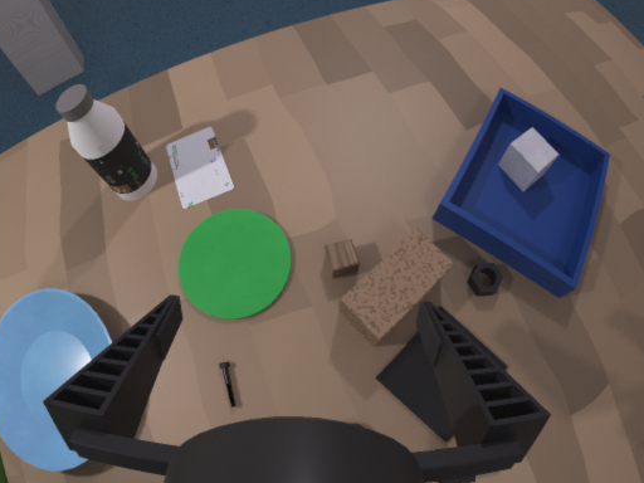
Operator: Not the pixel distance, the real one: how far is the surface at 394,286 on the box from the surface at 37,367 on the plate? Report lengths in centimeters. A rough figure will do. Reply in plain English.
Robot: My estimate is 34 cm.
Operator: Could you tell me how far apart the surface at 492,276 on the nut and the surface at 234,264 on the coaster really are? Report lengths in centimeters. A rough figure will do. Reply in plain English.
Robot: roughly 22 cm
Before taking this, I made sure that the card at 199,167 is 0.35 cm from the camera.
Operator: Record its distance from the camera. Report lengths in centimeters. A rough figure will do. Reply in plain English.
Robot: About 37 cm, going by the photo. Is 0.35 cm a typo?
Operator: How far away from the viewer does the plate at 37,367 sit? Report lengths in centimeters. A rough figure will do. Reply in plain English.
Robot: Maybe 29 cm.
